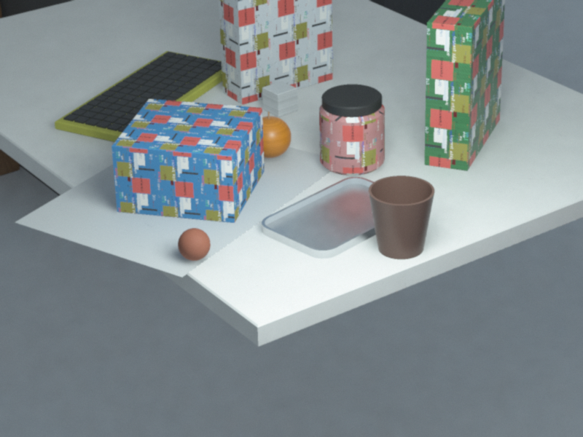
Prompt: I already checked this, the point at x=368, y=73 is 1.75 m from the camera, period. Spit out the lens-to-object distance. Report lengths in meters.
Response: The z-distance from the camera to the point at x=368, y=73 is 1.75 m.

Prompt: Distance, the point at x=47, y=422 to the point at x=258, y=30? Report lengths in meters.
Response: Measured in 3D, the distance from the point at x=47, y=422 to the point at x=258, y=30 is 0.82 m.

